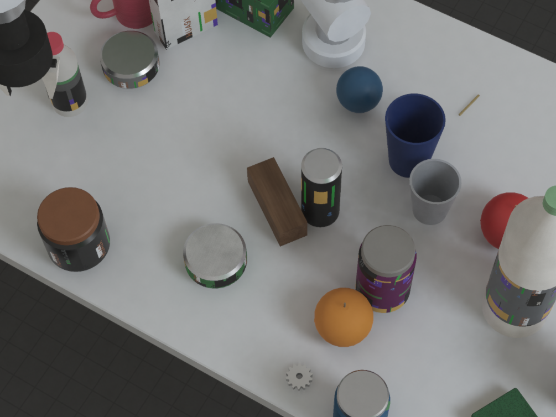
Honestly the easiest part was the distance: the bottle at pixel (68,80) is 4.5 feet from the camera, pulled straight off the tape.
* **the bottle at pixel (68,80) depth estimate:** 4.5 feet
